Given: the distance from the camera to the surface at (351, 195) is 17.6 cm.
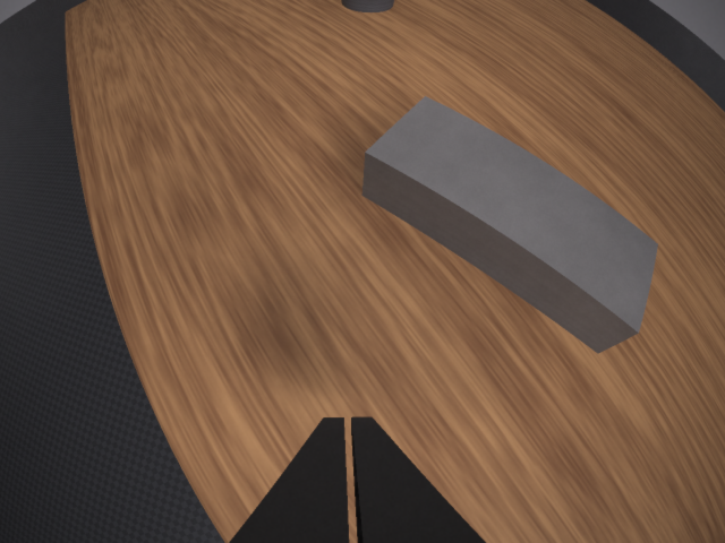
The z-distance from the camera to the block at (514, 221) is 13.8 cm.
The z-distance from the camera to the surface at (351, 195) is 17.6 cm.
